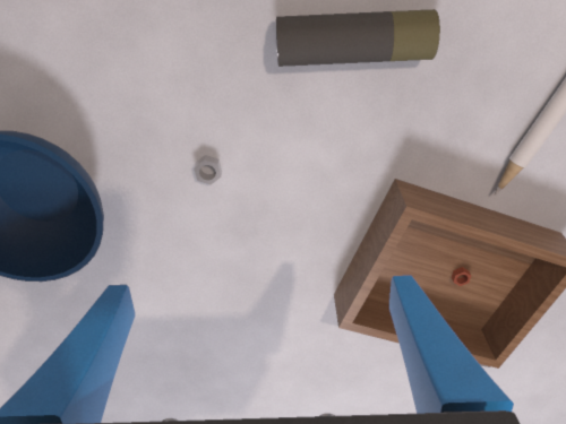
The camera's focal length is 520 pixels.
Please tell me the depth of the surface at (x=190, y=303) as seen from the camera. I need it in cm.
About 32.7 cm.
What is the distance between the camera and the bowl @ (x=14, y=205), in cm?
About 28.4 cm.
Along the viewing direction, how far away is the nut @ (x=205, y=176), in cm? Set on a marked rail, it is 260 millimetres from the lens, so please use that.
26 cm.
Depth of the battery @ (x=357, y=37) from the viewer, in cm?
About 21.1 cm.
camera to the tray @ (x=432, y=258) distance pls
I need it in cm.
About 28.9 cm.
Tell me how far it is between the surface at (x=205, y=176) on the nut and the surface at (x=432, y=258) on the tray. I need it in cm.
About 13.3 cm.
